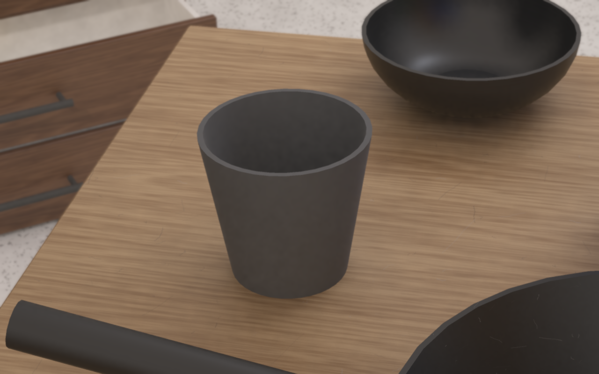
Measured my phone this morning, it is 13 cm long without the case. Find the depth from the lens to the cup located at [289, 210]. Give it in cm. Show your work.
True span ≈ 7.8 cm
Opposite edges: (208, 178), (358, 206)
Span in pixels = √((358 − 208)² + (206 − 178)²) = 153 px
Focal length ≈ 1430 px
Distance from the camera = focal length × true span / span in pixels = 1430 × 7.8 / 153 = 72.9 cm
